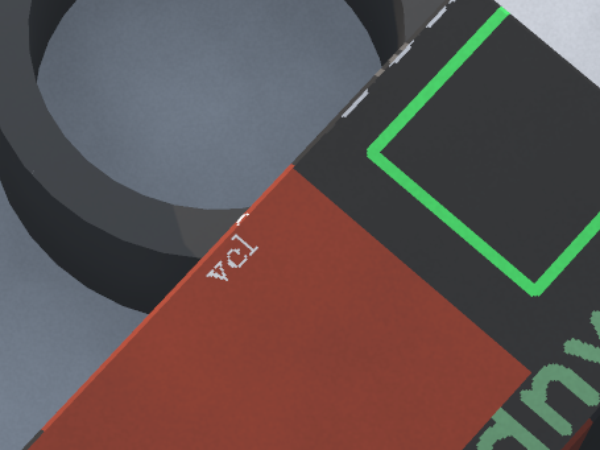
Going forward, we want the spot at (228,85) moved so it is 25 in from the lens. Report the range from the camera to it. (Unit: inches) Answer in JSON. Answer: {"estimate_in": 30}
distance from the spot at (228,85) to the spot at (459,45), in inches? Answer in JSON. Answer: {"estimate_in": 9}
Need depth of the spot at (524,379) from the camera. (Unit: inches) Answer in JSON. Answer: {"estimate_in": 21}
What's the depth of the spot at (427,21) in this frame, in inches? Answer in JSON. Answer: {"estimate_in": 21}
